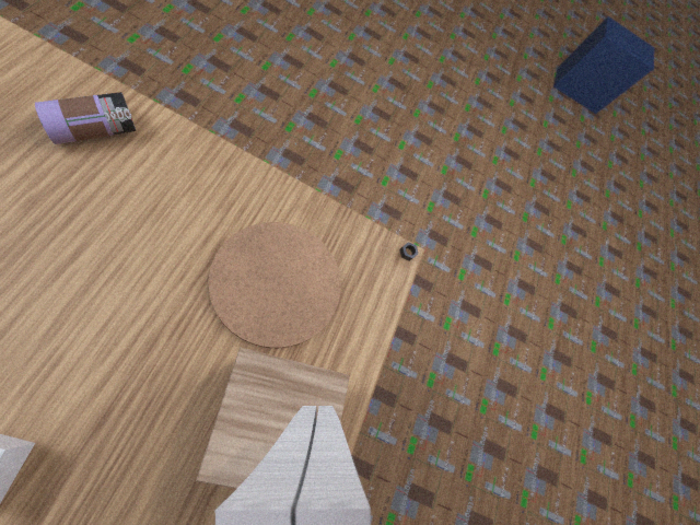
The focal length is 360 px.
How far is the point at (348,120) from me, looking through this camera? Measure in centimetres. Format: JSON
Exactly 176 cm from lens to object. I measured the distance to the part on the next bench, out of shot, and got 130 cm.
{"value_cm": 176}
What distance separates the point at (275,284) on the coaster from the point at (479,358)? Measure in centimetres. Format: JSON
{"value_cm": 142}
